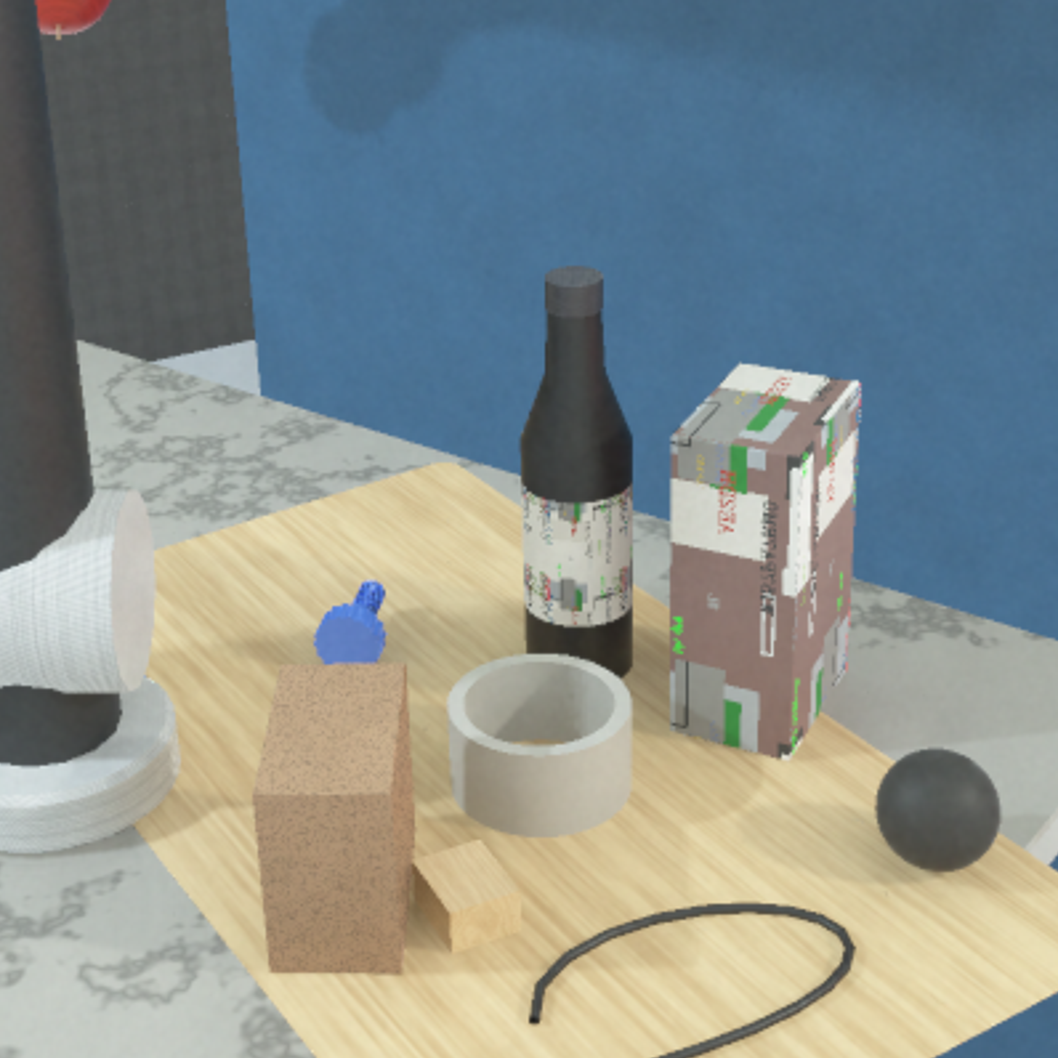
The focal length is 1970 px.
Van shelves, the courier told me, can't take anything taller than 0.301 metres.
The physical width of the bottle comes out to 0.057 metres.
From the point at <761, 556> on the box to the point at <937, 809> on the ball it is 0.148 metres.
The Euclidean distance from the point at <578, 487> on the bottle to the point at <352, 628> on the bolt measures 0.157 metres.
